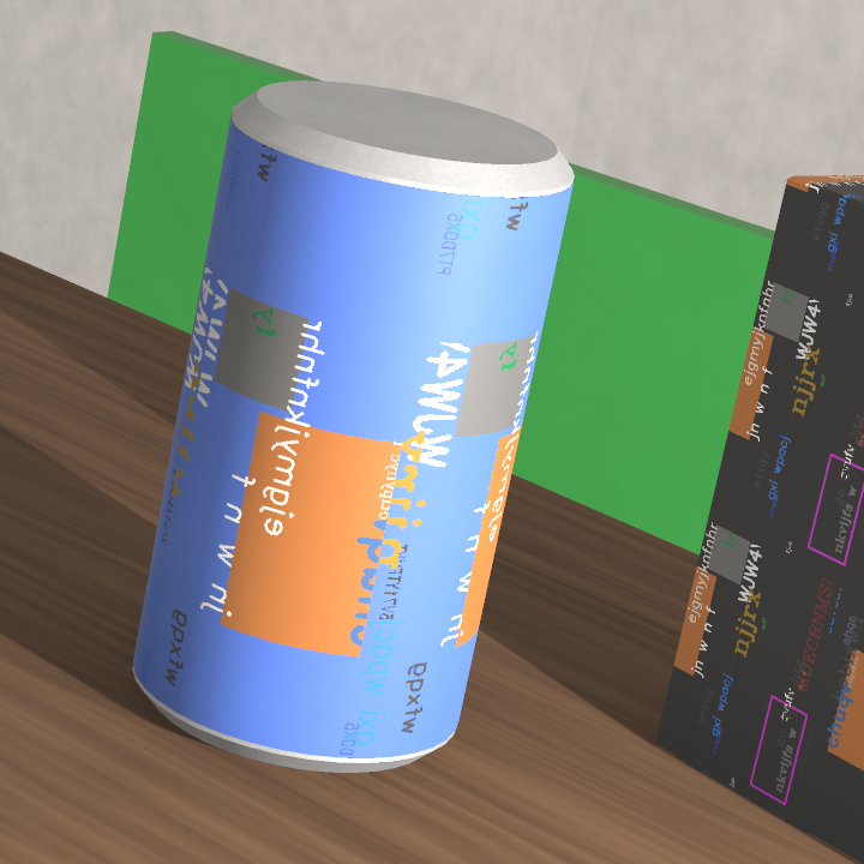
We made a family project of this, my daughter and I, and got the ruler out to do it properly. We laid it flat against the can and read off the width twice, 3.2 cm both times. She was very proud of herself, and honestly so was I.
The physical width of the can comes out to 3.2 cm.
